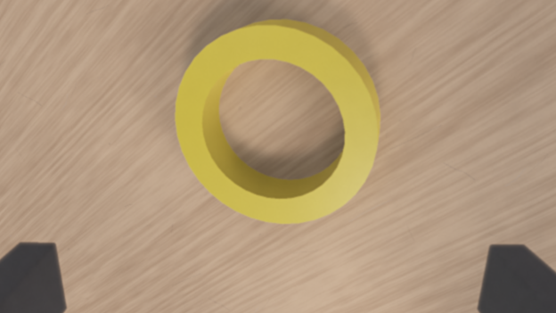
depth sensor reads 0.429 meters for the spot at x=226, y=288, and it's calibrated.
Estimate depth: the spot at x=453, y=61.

That's 0.294 meters.

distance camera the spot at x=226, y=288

Using the given value, 0.429 meters.

